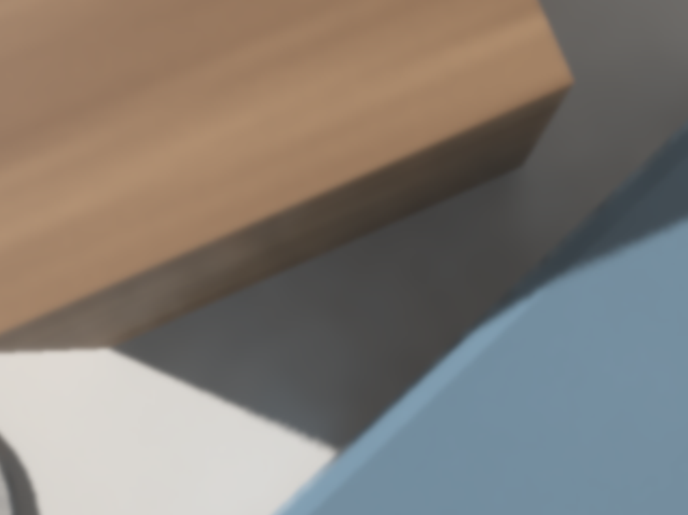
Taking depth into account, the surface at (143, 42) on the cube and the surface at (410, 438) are 31 millimeters apart.
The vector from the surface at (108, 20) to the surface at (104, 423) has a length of 47 millimeters.
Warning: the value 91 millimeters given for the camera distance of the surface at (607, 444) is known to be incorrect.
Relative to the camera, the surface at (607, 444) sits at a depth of 90 millimeters.
